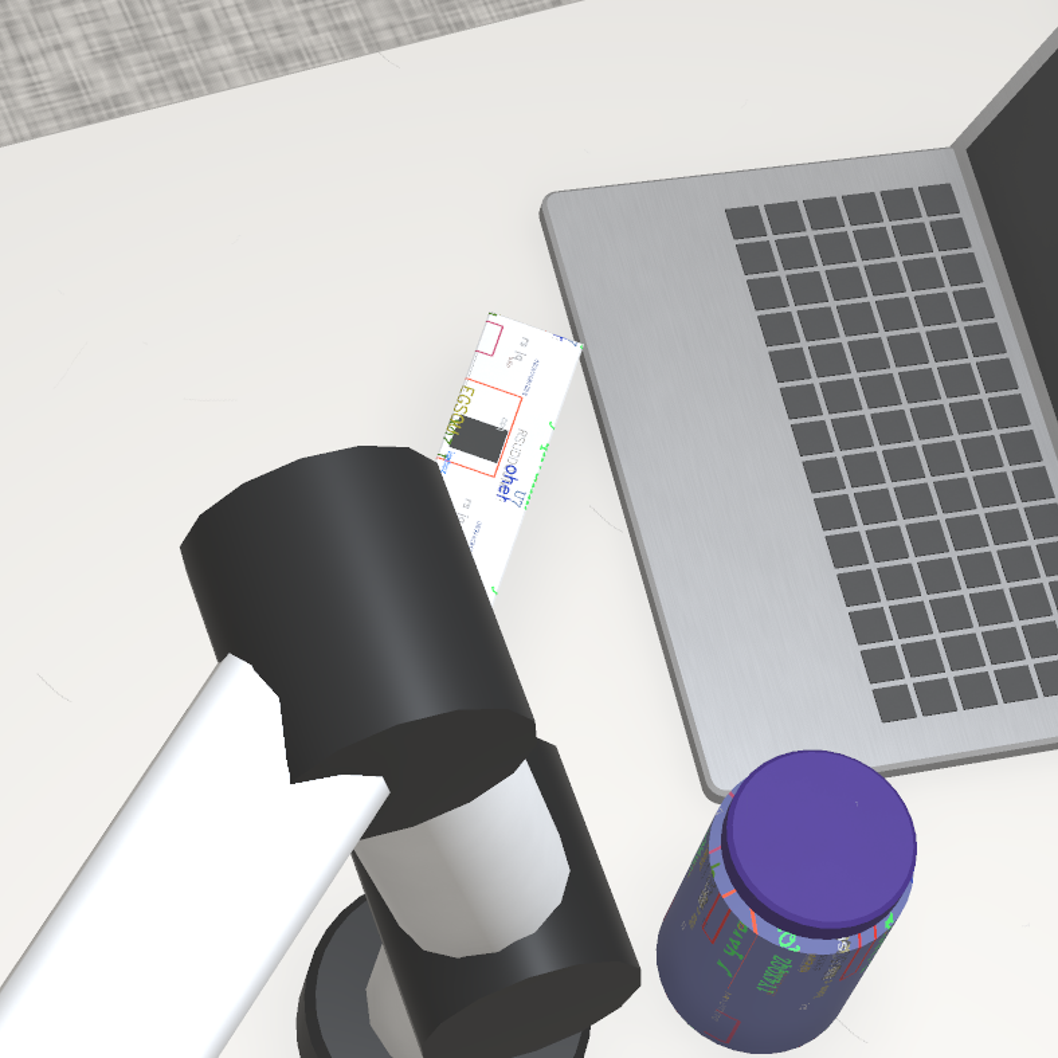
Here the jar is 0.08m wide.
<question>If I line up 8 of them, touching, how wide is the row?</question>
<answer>0.64m.</answer>
